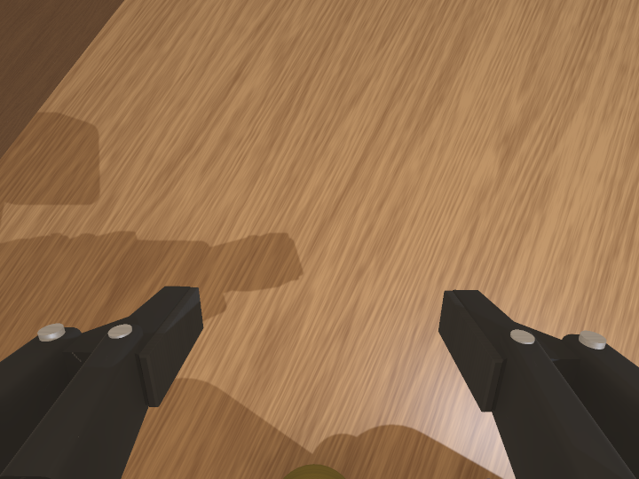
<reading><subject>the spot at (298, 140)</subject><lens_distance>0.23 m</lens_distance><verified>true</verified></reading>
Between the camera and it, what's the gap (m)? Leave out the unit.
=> 0.23
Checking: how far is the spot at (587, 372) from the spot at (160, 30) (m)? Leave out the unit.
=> 0.31
